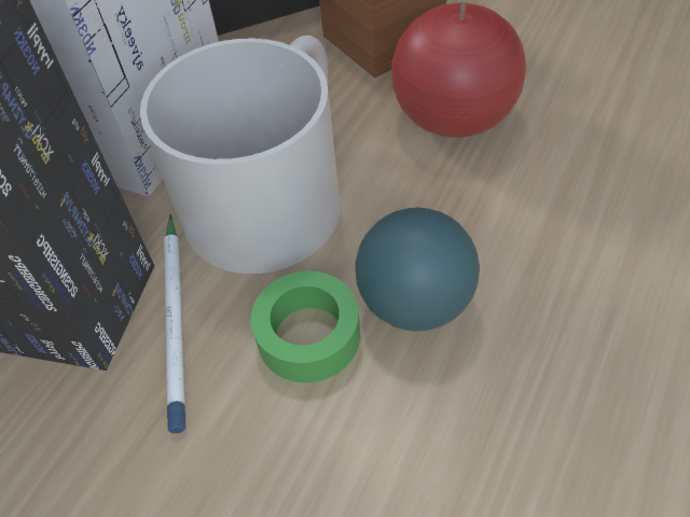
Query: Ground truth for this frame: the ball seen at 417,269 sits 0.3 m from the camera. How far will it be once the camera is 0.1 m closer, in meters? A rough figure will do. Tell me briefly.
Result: It works out to 0.2 m.
